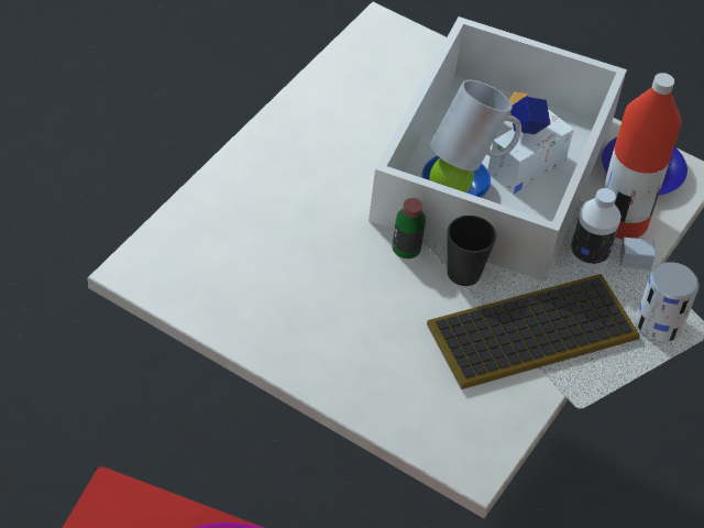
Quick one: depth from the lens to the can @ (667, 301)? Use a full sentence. The distance from the camera to the can @ (667, 301) is 2.42 m.
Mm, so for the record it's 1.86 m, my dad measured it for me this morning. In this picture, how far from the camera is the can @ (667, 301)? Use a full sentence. The camera sees the can @ (667, 301) at a depth of 1.86 m.
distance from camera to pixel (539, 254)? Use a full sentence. Pixel (539, 254) is at a depth of 1.93 m.
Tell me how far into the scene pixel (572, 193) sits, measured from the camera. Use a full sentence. Seen from the camera, pixel (572, 193) lies at a depth of 1.94 m.
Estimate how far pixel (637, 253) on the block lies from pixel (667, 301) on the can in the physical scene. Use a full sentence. The direct distance between pixel (667, 301) on the can and pixel (637, 253) on the block works out to 0.12 m.
